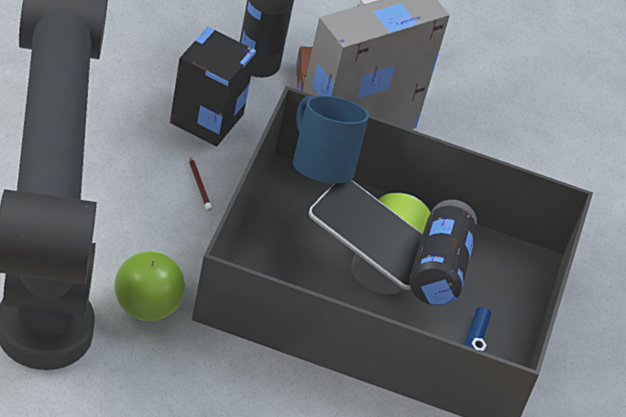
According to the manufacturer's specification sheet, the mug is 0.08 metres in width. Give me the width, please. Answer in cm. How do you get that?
True span ≈ 8.0 cm (from the question)
There's nothing to calculate: the width is 8.0 cm.
